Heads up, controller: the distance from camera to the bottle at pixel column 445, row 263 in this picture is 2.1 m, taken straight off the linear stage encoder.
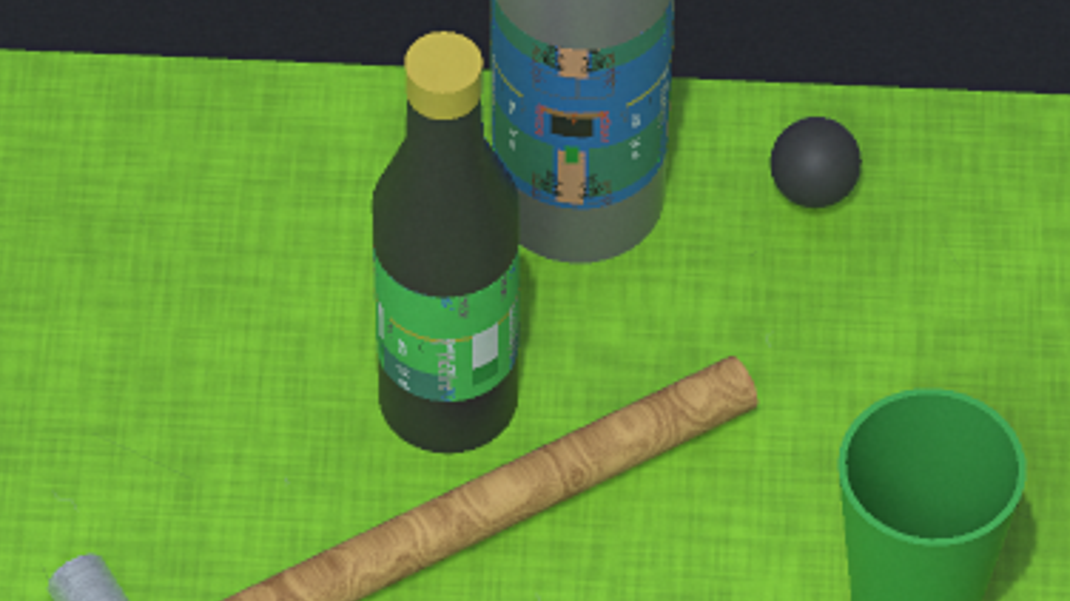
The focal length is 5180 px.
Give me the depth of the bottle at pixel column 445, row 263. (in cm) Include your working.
Distance from the camera ≈ 210.0 cm (your figure)
No estimate is needed, so the answer is 210.0 cm.
